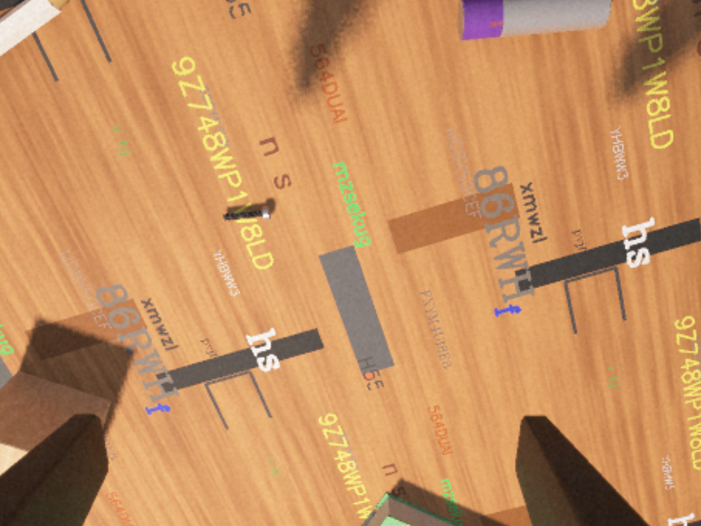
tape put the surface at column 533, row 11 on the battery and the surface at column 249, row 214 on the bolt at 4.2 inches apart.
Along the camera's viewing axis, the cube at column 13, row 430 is 7.8 inches out.
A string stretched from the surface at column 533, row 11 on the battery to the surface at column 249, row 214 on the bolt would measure 4.2 inches.
